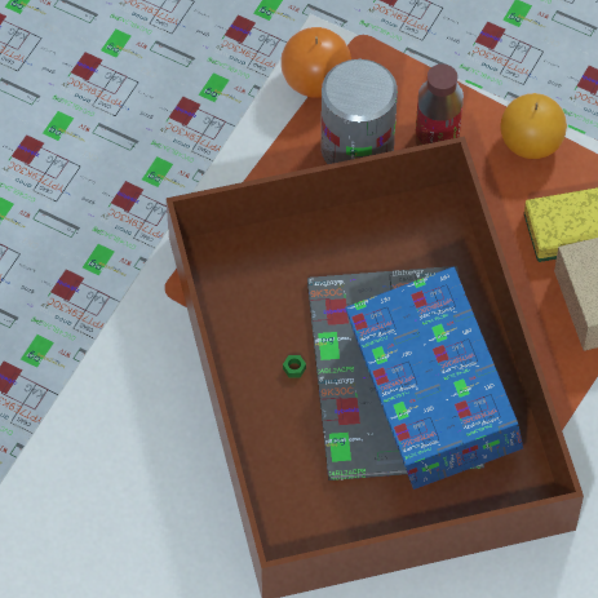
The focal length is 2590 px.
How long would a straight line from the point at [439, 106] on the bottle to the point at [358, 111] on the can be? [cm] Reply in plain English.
Straight line: 9 cm.
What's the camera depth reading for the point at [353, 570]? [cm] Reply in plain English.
Maybe 237 cm.
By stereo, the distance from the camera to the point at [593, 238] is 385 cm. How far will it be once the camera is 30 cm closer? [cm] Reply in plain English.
Going by the figure you gave, it's 355 cm.
